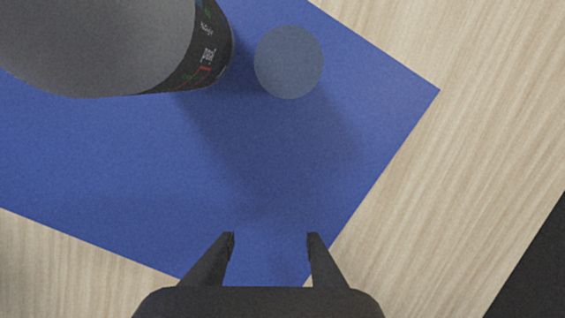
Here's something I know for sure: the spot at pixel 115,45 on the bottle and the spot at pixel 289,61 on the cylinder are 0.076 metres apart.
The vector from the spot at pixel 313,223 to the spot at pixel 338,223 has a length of 0.023 metres.
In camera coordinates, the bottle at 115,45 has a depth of 0.064 metres.
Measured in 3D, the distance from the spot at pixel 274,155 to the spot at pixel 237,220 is 0.068 metres.
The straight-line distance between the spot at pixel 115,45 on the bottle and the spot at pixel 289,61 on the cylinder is 0.076 metres.
